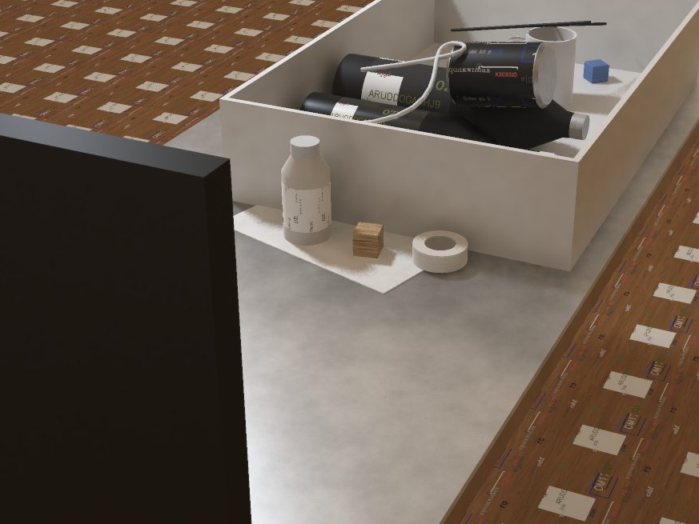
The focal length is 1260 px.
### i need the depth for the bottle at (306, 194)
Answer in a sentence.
That's 128.1 centimeters.

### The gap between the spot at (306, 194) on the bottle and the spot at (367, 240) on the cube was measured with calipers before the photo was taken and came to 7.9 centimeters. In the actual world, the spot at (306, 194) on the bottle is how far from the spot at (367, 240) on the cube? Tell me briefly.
7.9 centimeters

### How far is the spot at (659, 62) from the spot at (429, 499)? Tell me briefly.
72.7 centimeters

